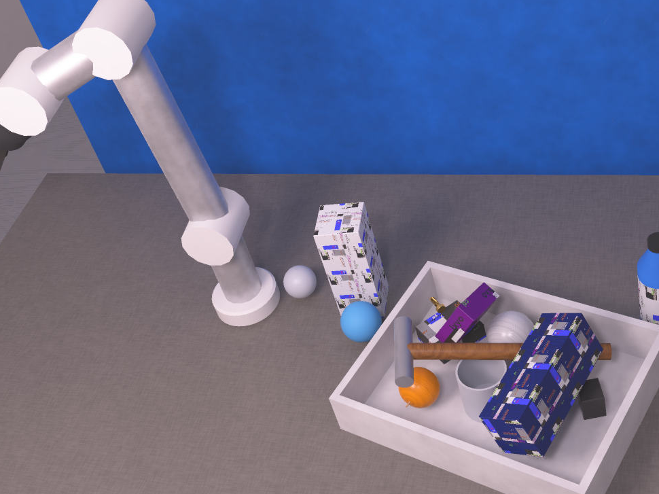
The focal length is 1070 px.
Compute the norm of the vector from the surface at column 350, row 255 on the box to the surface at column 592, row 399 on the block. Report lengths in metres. About 0.43 metres.
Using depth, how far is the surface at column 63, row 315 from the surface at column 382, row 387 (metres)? Estimated: 0.65 metres.
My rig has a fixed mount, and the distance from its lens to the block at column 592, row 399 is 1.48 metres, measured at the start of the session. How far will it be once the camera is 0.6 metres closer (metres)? It works out to 0.88 metres.
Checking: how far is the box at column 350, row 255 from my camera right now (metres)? Depth: 1.65 metres.
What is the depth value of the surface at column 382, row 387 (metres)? It's 1.64 metres away.
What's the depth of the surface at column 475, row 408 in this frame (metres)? 1.53 metres.
